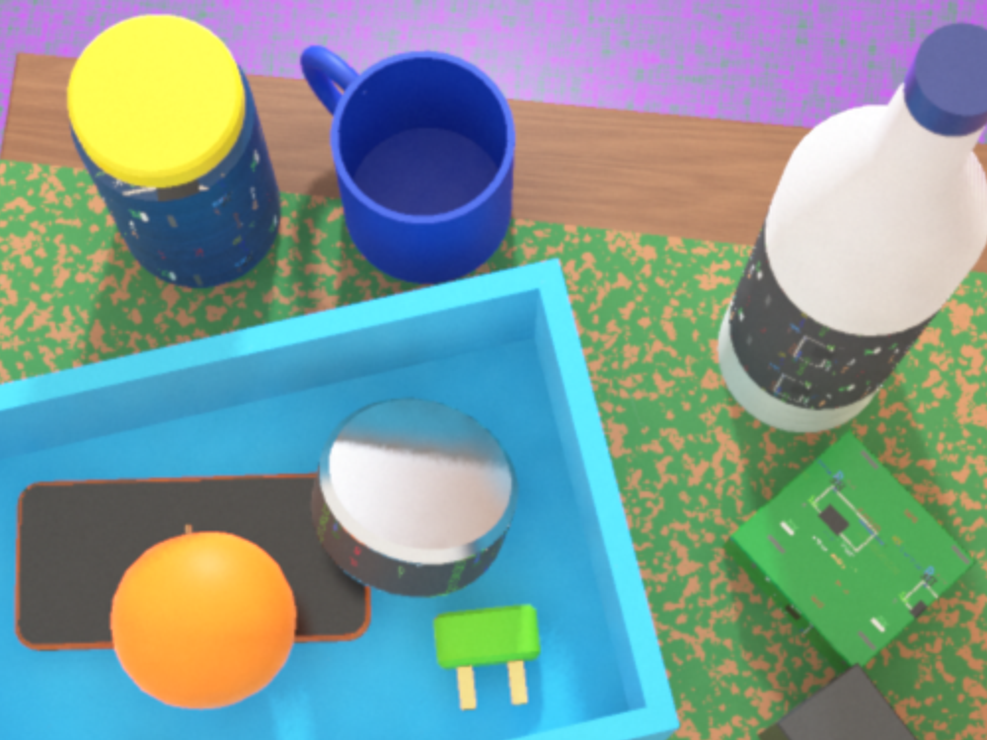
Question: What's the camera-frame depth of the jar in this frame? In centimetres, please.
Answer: ~75.2 centimeters

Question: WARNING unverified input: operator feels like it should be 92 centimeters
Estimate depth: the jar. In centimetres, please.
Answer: ~75.2 centimeters

